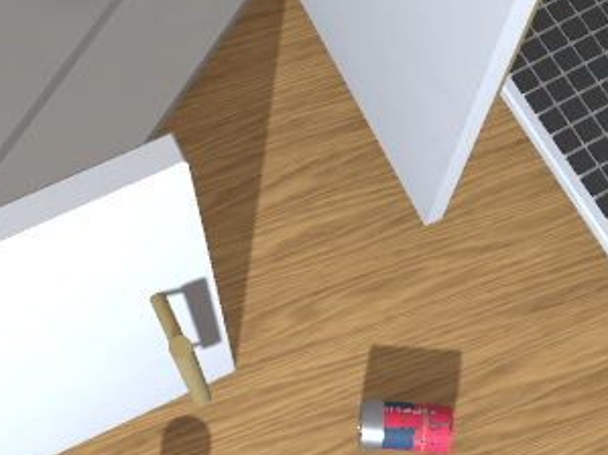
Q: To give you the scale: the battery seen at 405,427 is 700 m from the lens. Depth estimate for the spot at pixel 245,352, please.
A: About 750 mm.
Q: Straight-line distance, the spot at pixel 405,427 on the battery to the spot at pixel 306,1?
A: About 339 mm.
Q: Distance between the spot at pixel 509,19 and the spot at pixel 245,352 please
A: About 343 mm.
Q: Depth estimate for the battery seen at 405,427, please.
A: Roughly 703 mm. The 700 m figure must have the wrong number or unit.
